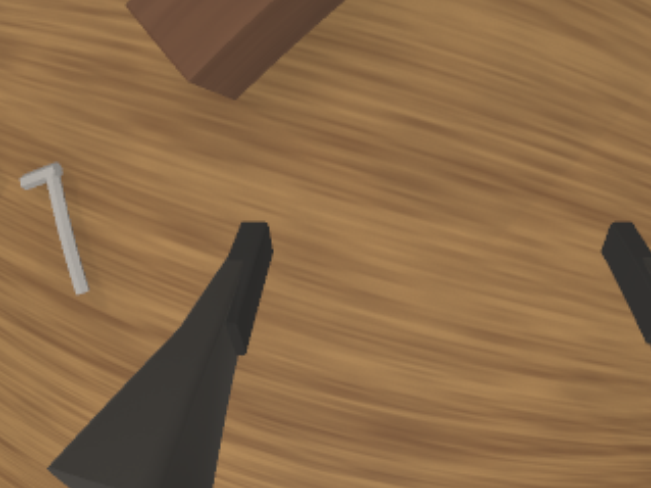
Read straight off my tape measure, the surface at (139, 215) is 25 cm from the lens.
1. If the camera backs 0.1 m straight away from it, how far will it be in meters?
0.35 m
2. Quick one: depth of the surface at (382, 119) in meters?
0.225 m
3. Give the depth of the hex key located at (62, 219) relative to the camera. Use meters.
0.249 m
